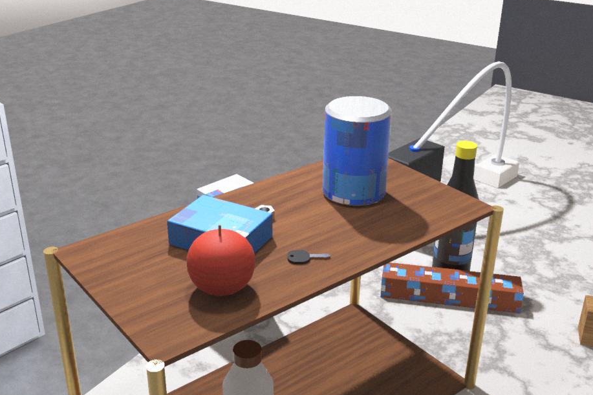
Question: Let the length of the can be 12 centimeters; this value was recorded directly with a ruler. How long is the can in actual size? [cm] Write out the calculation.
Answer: True span = 12.0 cm (your figure)
Answer: 12.0 cm
